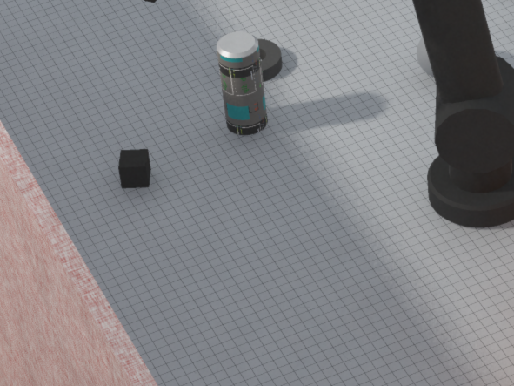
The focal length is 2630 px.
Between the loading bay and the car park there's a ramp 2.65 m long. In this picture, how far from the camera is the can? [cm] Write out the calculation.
Physical size: about 13.9 cm
Edges: (235, 31), (248, 135)
Apparent size = sqrt((248 - 235)^2 + (135 - 31)^2) = 105 px
Distance = focal length * physical size / apparent size = 2630 * 13.9 / 105 = 348.2 cm
